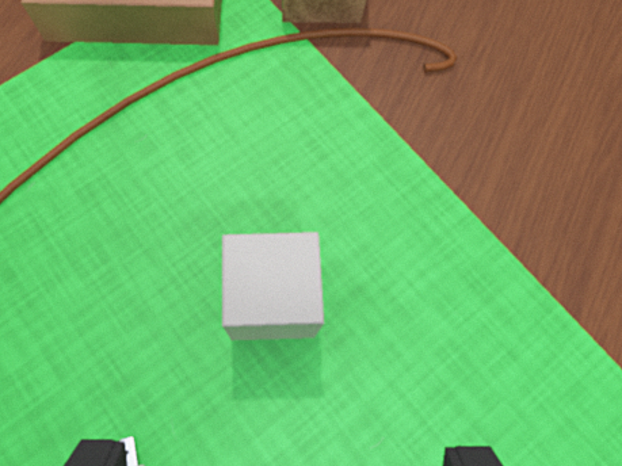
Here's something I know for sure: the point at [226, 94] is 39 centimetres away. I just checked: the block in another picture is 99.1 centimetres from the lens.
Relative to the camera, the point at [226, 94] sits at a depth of 39 centimetres.
